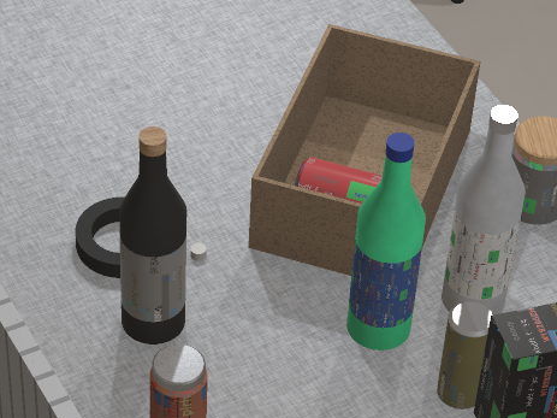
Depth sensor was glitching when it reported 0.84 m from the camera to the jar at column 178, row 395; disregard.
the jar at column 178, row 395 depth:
2.26 m
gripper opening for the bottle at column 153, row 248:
0.07 m
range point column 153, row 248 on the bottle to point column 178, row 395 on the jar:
0.17 m
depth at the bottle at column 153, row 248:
2.31 m
